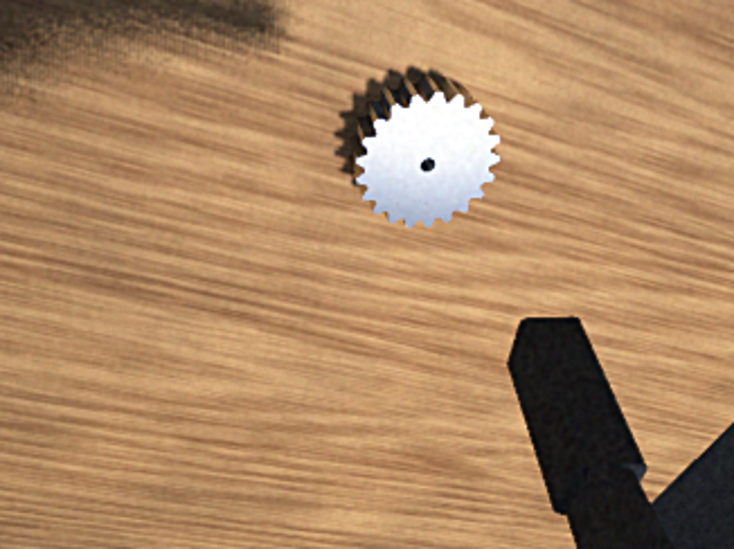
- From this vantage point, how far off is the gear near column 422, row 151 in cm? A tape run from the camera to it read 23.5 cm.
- 23.5 centimetres.
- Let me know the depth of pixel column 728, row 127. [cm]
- 27.4 centimetres.
